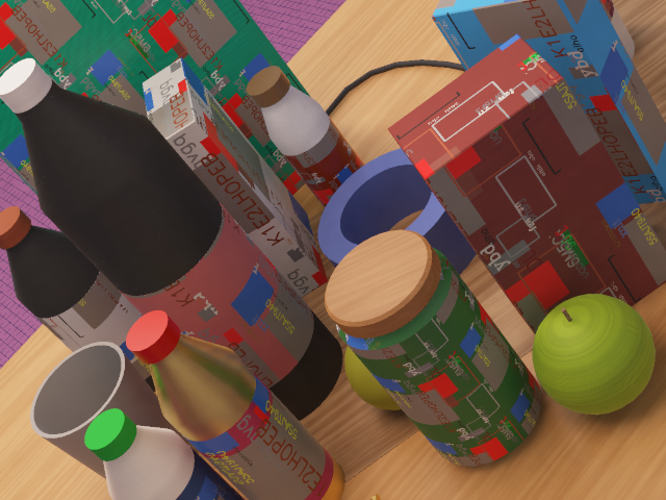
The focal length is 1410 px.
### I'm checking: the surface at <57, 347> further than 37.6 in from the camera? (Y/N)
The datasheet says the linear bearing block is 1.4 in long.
Y

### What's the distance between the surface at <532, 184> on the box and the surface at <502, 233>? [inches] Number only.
1.4

